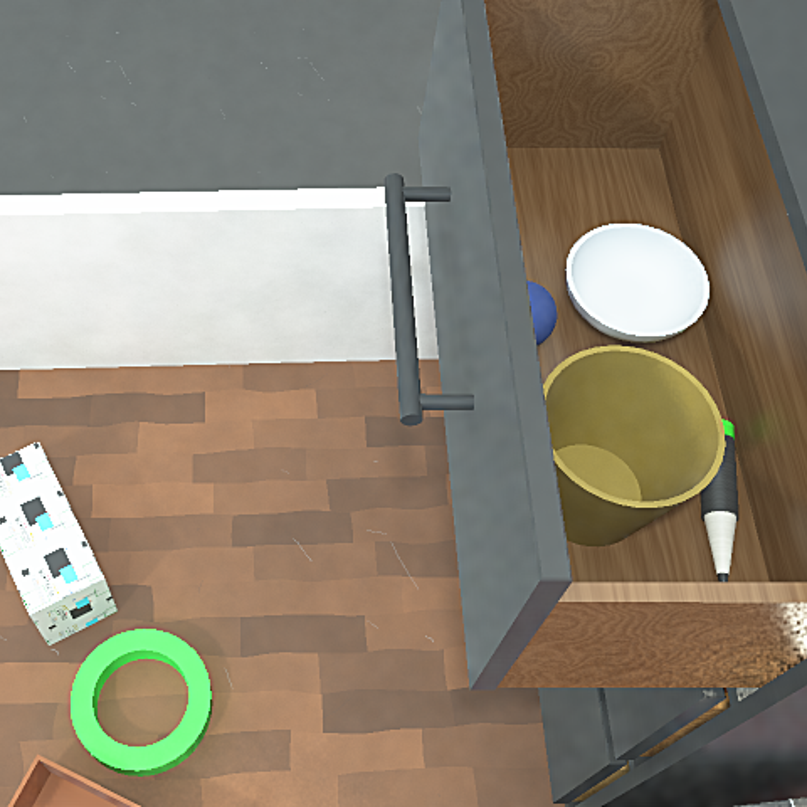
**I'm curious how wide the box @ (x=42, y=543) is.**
For the box @ (x=42, y=543), the width is 61mm.

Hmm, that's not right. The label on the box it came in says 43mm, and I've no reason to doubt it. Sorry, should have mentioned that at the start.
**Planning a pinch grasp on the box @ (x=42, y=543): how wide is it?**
Measured across, the box @ (x=42, y=543) comes to 43mm.

